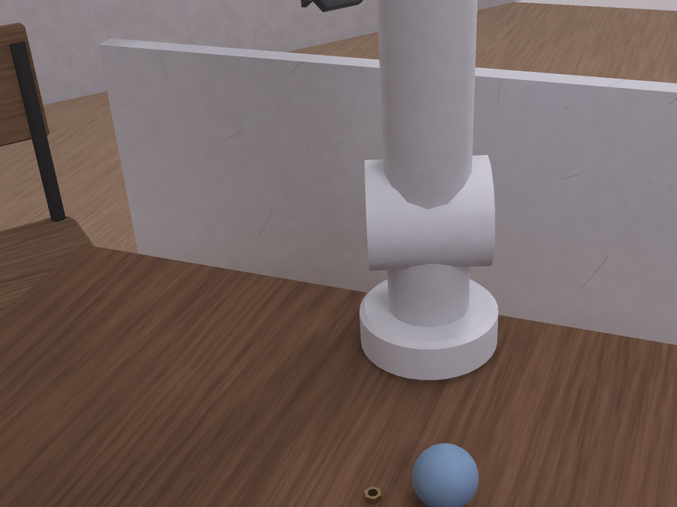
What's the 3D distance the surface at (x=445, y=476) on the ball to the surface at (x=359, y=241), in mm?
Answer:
360 millimeters
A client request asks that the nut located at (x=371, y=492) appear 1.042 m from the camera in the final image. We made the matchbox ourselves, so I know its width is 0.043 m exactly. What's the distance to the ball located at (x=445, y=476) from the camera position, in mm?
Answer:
537 millimeters
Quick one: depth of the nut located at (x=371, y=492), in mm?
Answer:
574 millimeters
